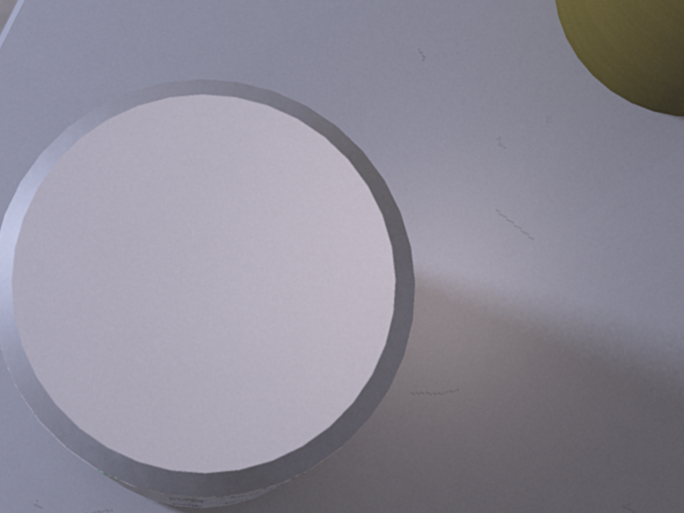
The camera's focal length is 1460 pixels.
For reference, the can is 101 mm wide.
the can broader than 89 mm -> Yes.
